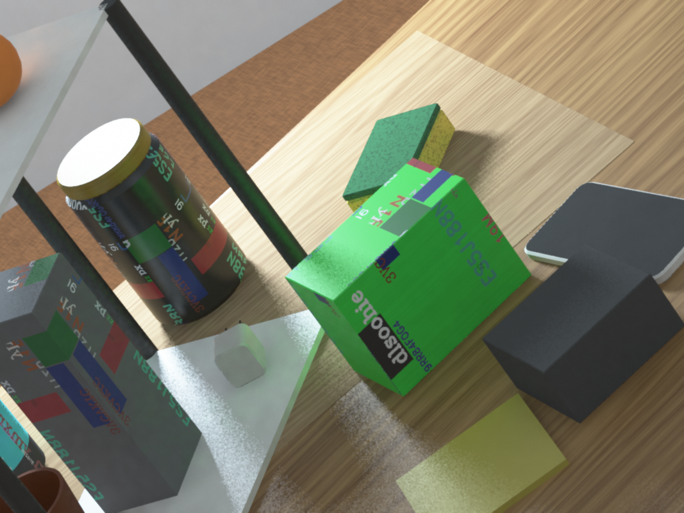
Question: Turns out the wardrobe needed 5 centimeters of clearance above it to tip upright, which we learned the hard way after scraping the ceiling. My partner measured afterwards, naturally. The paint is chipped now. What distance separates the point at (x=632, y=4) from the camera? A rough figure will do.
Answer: 283 centimeters.

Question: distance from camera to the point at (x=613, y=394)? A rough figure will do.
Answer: 243 centimeters.

